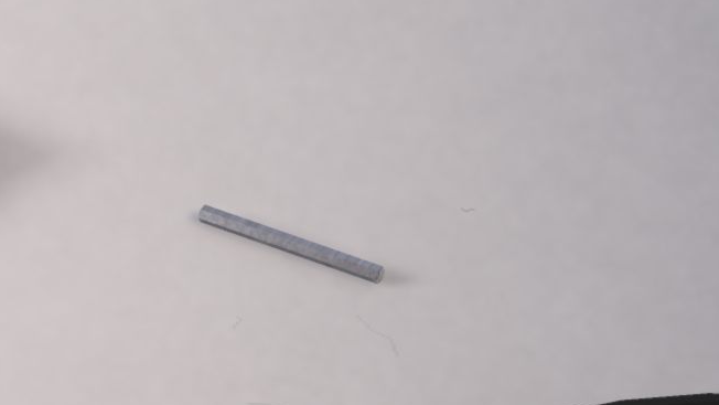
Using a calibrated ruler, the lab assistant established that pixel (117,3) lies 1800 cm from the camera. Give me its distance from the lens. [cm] That 1800 cm doesn't fit this picture. I'd estimate 102.8 cm.
